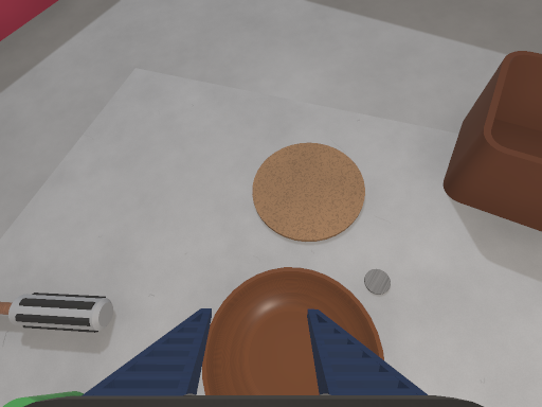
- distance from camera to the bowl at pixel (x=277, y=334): 22.9 centimetres
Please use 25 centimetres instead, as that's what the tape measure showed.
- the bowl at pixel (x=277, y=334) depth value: 25 centimetres
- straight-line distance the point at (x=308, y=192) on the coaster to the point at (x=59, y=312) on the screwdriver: 24 centimetres
